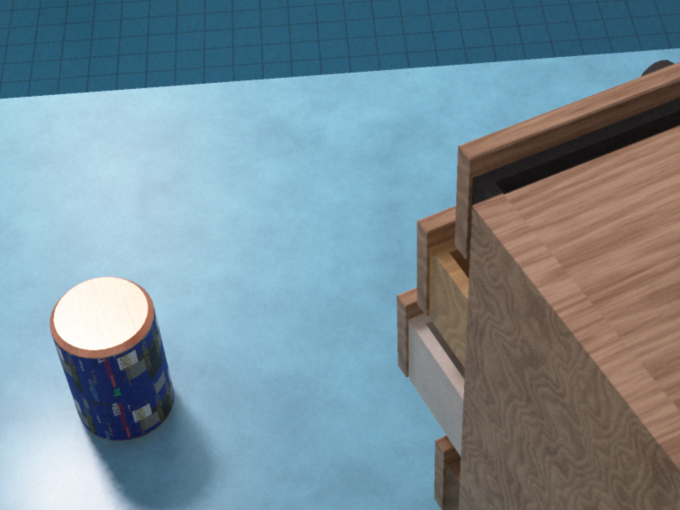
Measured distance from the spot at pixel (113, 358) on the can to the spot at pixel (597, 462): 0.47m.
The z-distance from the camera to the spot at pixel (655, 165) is 0.66m.
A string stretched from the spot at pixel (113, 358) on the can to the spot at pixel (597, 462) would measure 0.47m.
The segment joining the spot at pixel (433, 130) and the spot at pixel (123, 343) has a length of 0.44m.
